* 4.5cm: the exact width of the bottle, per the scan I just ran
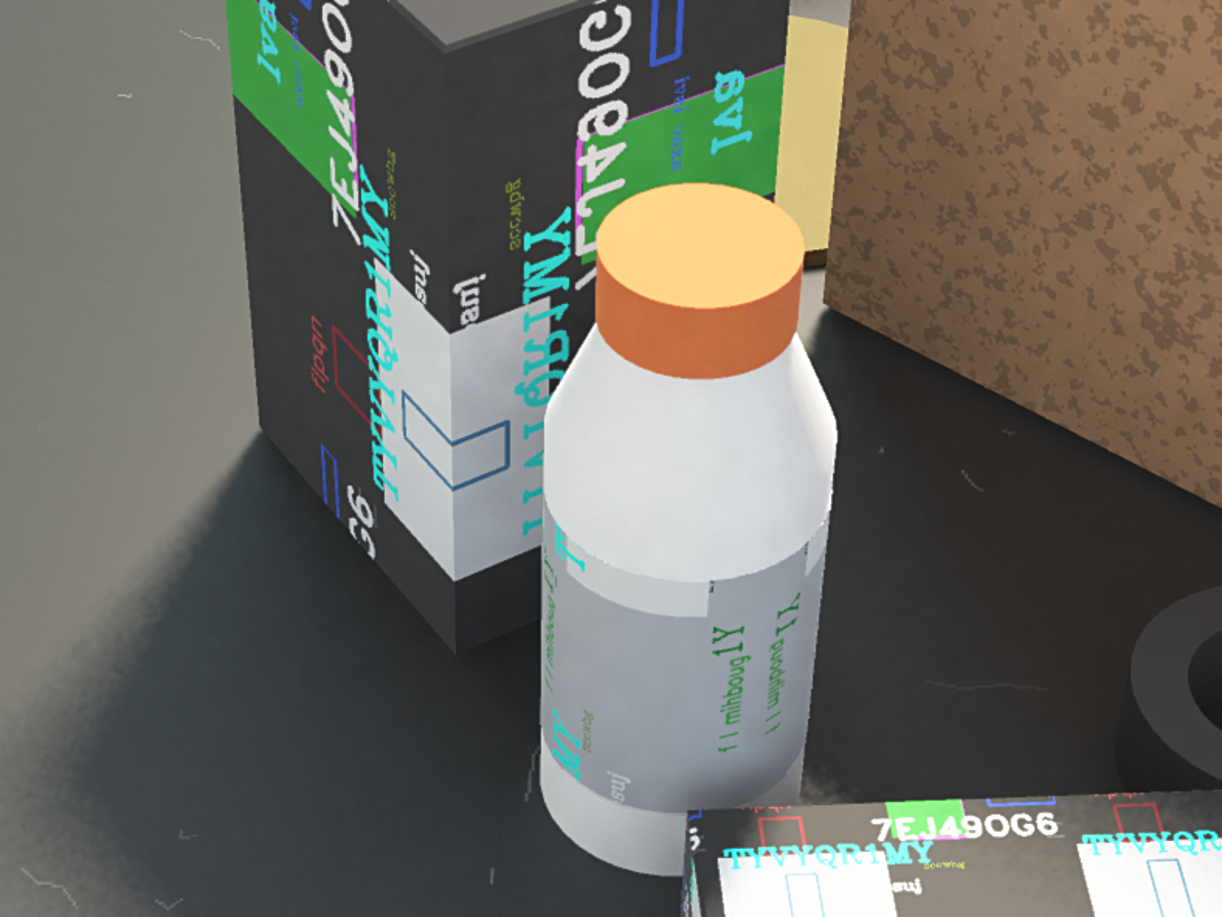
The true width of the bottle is 4.5cm.
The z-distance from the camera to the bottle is 43.2cm.
